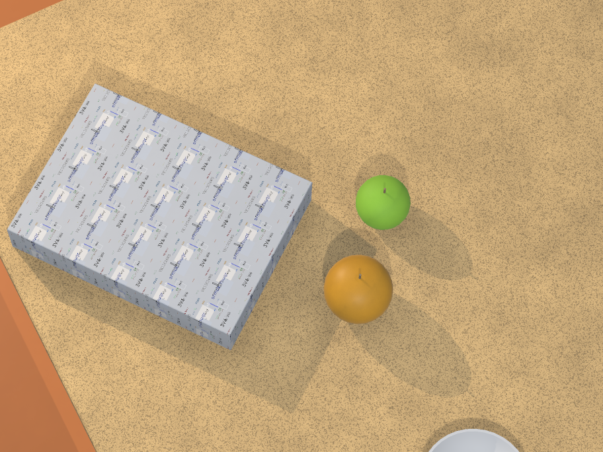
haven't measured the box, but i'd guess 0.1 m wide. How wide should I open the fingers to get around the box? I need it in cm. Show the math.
Distance ≈ 215.0 cm
Opposite edges: (49, 160), (275, 268)
Size in pixels = √((275 - 49)² + (268 - 160)²) = 250 px
Focal length ≈ 1840 px
Real size = distance × size in pixels / focal length = 215.0 × 250 / 1840 = 29.2 cm
